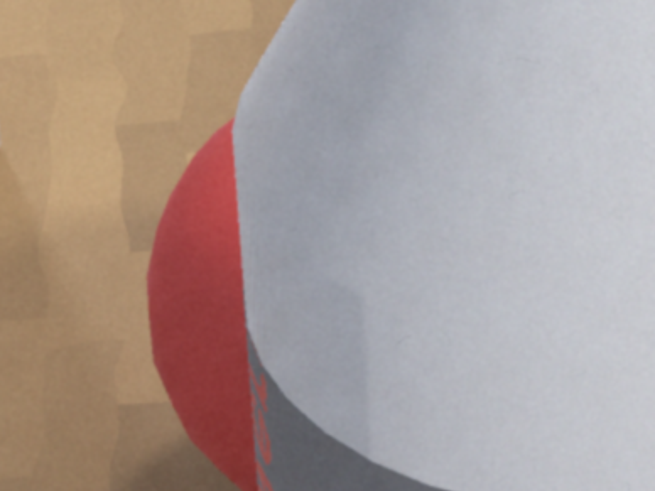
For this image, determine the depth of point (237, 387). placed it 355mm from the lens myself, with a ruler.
355mm
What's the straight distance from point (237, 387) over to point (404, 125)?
approximately 131mm
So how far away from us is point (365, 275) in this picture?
approximately 230mm
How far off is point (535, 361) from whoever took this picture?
approximately 226mm
